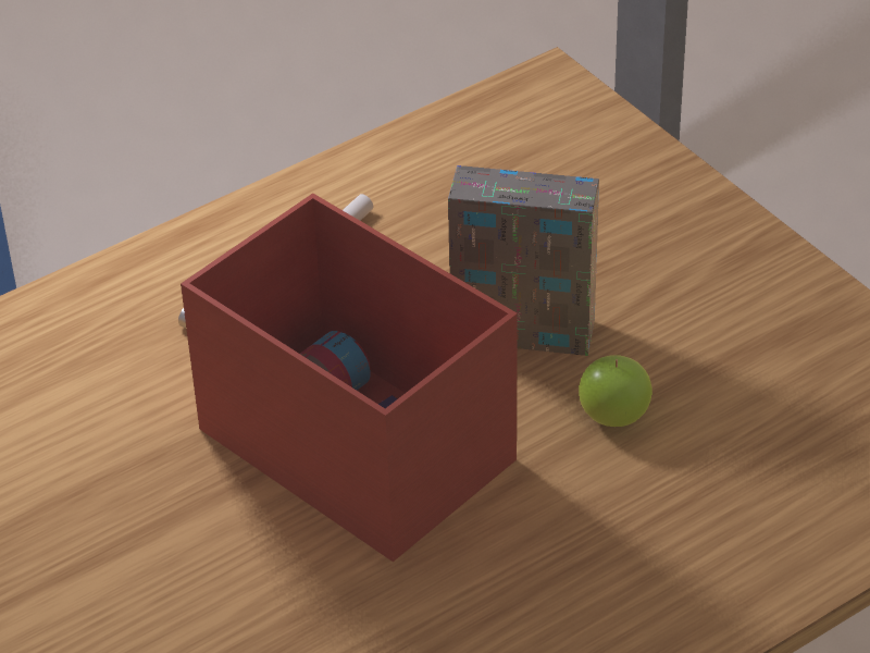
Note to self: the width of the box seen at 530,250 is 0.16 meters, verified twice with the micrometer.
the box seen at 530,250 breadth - 0.16 meters
